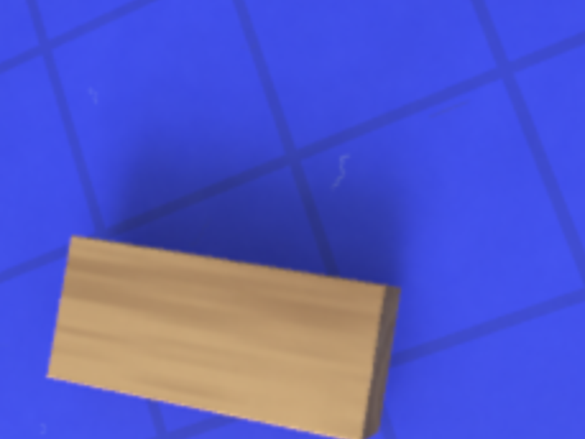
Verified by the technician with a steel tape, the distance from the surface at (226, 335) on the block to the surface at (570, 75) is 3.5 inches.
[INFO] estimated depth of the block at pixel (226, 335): 7.4 inches
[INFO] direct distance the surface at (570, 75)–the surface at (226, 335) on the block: 3.5 inches
